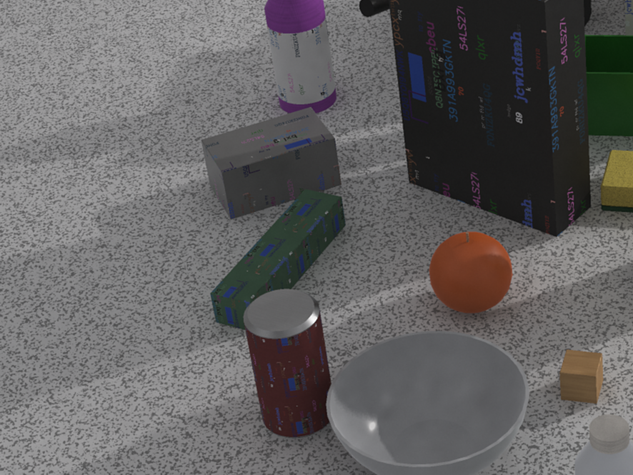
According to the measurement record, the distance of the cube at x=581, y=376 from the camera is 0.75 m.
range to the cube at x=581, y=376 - 0.75 m
